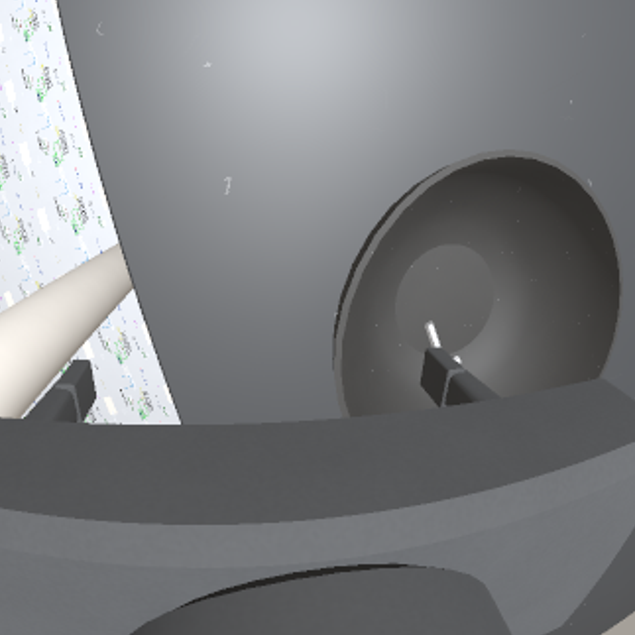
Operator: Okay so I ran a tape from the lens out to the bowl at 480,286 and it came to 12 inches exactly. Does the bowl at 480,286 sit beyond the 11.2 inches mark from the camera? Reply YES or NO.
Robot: YES
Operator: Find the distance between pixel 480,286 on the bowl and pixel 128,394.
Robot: In the real scene, pixel 480,286 on the bowl and pixel 128,394 are separated by 57.5 inches, point to point.
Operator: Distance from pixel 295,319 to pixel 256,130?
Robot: The direct distance between pixel 256,130 and pixel 295,319 works out to 5 inches.
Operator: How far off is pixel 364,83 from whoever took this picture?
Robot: In camera coordinates, pixel 364,83 has a depth of 9.8 inches.
